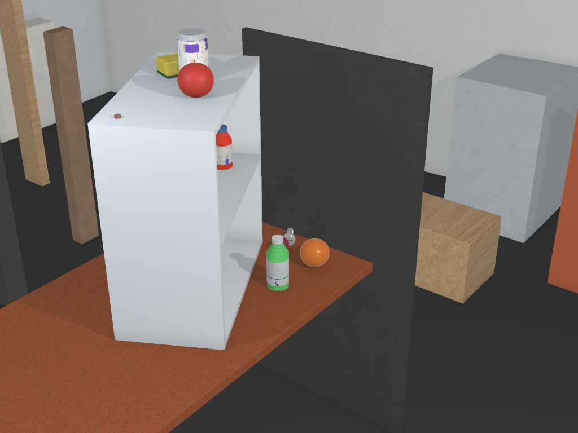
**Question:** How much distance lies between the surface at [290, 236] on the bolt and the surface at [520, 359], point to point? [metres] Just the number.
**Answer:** 1.35

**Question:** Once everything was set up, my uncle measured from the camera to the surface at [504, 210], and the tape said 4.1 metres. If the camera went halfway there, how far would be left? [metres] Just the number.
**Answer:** 2.05

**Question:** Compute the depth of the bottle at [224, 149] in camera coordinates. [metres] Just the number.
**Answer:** 2.21

